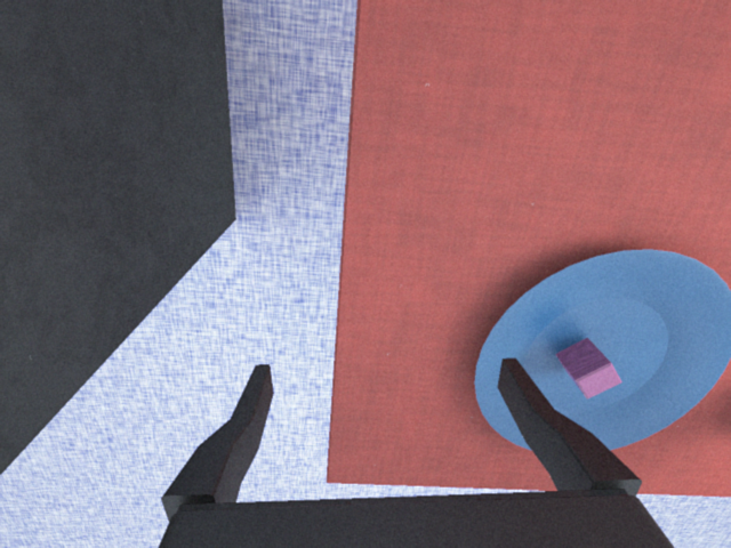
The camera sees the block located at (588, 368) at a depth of 27 cm.
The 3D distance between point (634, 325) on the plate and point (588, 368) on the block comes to 6 cm.
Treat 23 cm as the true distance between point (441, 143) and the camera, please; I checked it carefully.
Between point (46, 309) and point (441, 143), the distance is 43 cm.
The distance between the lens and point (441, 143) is 23 cm.
